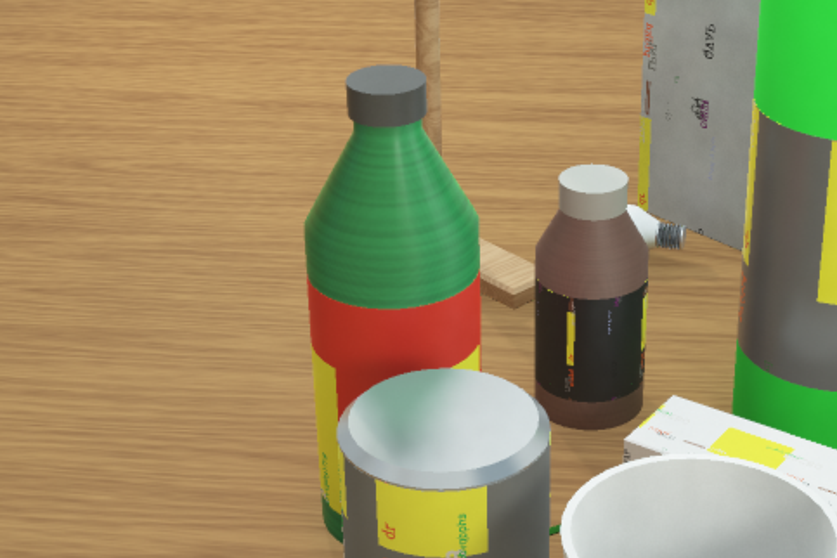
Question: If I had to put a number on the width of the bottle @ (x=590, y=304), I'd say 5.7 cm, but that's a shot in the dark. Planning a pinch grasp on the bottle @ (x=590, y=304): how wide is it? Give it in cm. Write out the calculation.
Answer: Depth ≈ 77.5 cm
Opposite edges: (536, 297), (647, 297)
Apparent size = 647 − 536 = 111 px
Focal length ≈ 1750 px
Real size = depth × apparent size / focal length = 77.5 × 111 / 1750 = 4.9 cm
